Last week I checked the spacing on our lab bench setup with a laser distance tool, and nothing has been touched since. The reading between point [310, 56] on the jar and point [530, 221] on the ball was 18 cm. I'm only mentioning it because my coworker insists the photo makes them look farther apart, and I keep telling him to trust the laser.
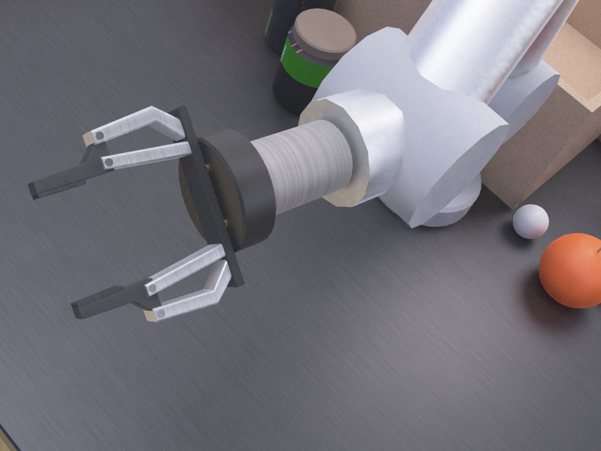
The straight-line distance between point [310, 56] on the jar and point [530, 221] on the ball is 18 cm.
